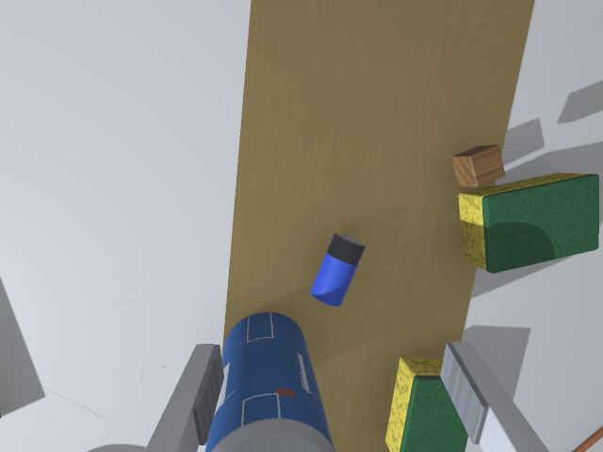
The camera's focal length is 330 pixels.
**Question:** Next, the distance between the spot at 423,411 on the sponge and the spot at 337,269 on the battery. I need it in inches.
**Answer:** 5.5 in

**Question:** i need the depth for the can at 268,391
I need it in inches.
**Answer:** 6.7 in

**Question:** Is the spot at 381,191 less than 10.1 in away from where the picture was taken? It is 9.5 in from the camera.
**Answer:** Yes

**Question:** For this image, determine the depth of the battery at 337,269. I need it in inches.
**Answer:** 8.8 in

